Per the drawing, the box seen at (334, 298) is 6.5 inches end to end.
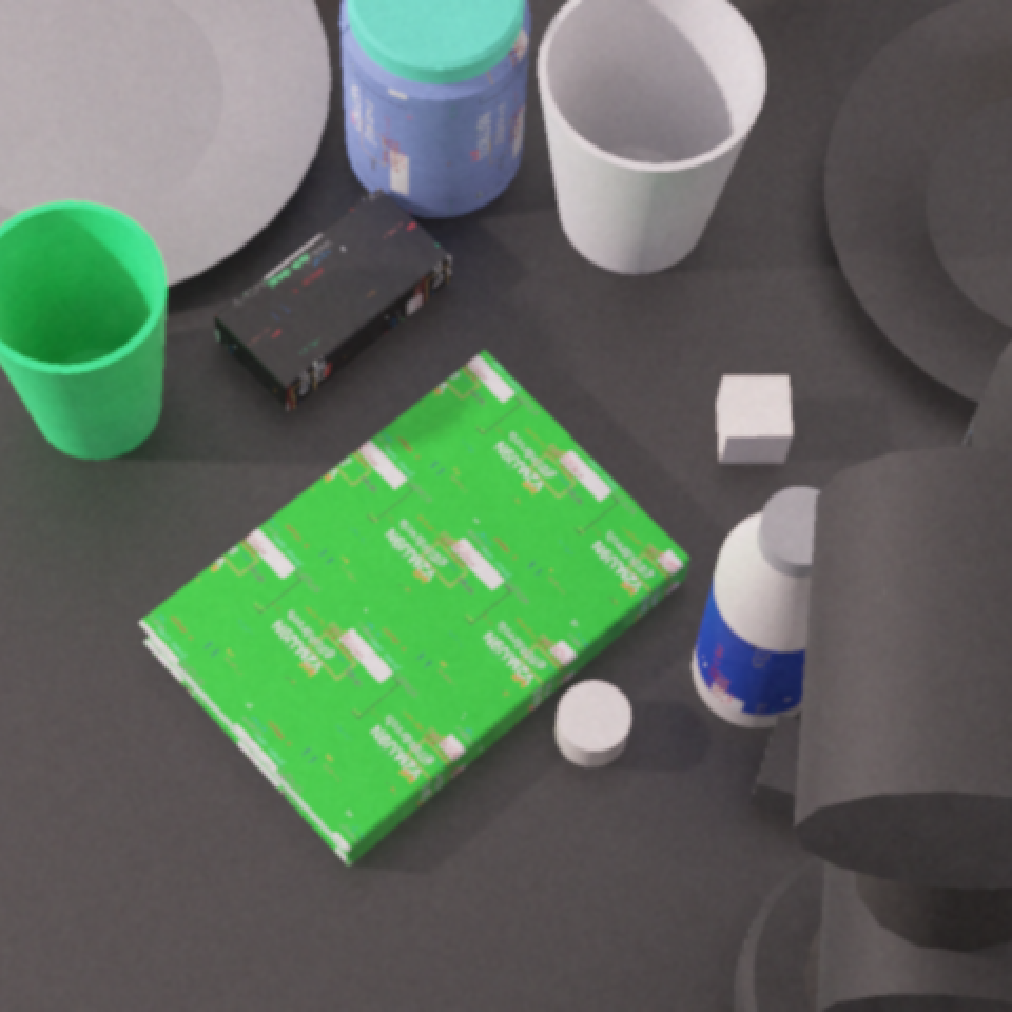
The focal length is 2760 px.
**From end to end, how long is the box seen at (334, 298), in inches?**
6.5 inches.

